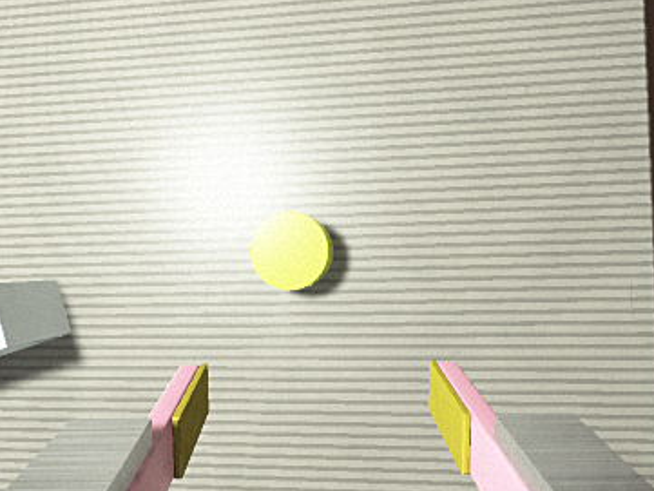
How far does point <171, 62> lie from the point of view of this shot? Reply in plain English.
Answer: The depth of point <171, 62> is 469 mm.
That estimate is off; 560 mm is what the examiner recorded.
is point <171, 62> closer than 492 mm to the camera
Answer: No
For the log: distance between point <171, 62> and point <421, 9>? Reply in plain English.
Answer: The 3D distance between point <171, 62> and point <421, 9> comes to 243 mm.
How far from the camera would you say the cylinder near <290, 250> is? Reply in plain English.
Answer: The camera sees the cylinder near <290, 250> at a depth of 501 mm.
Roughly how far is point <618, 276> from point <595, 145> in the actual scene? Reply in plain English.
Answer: Measured point to point, point <618, 276> and point <595, 145> are 116 mm apart.
